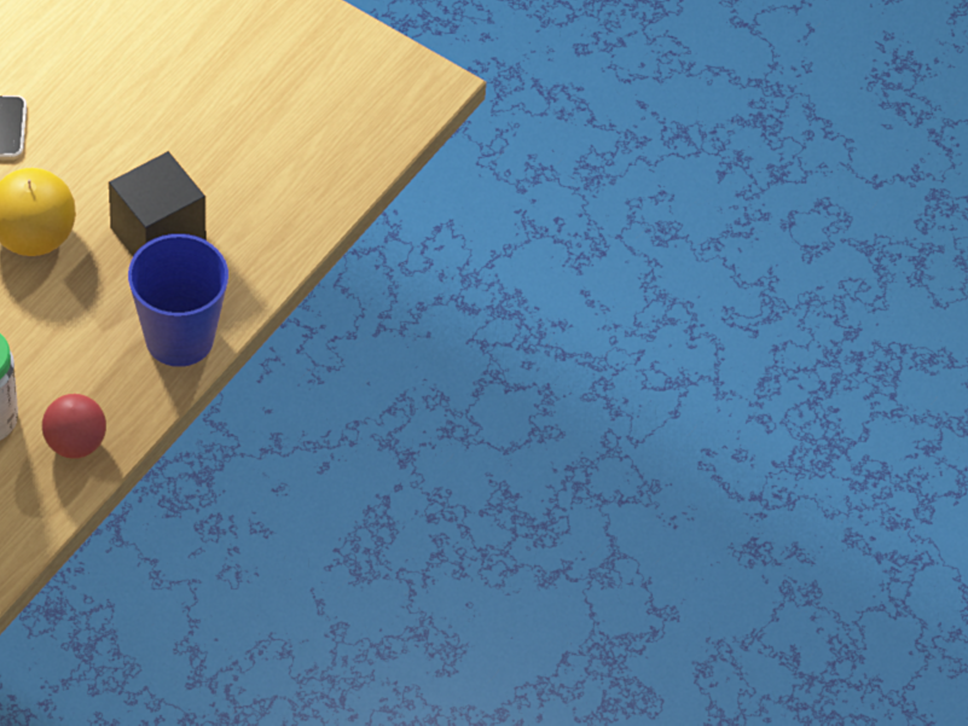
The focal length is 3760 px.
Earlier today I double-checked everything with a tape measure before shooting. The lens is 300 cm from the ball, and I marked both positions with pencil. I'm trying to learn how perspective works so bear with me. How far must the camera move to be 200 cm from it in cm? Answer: 100
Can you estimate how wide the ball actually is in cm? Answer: 5
